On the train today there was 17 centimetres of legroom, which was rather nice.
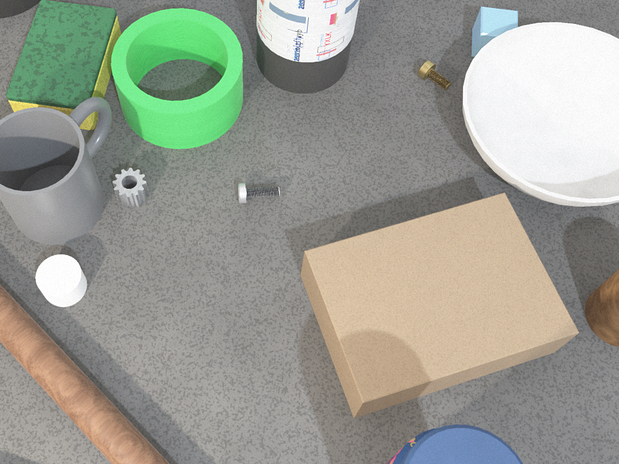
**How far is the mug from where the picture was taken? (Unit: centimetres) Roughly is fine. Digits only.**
56

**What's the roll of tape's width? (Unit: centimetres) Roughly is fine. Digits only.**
9

